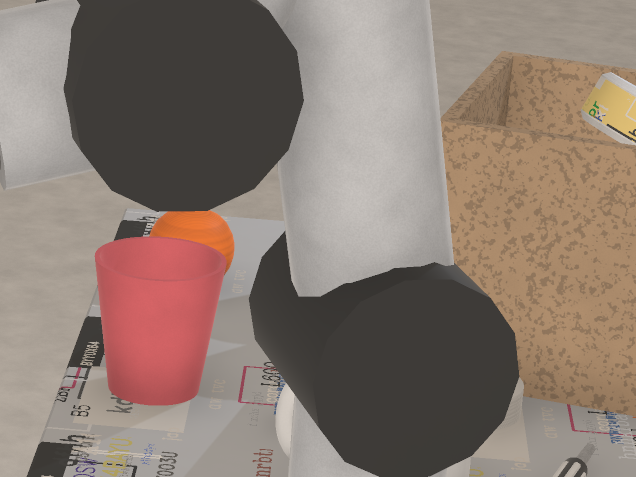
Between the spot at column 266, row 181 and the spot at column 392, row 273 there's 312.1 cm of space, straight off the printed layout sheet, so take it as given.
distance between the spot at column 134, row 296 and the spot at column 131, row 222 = 35.7 cm
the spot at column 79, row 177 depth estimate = 393.7 cm
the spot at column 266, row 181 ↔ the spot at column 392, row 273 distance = 312.1 cm
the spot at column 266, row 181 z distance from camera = 400 cm
